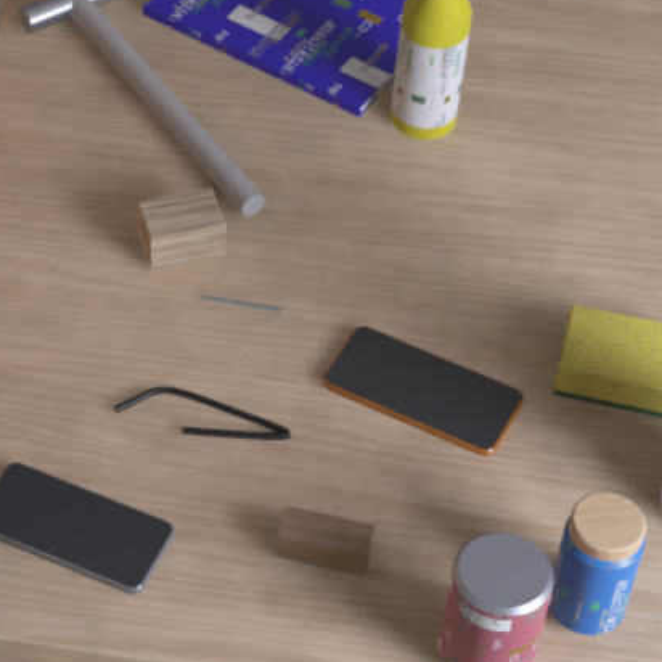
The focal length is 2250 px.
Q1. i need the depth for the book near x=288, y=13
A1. 219 centimetres from the camera.

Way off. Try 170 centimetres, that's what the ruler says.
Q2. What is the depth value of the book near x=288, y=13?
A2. The camera is 170 centimetres from the book near x=288, y=13.

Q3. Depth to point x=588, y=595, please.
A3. It's 133 centimetres away.

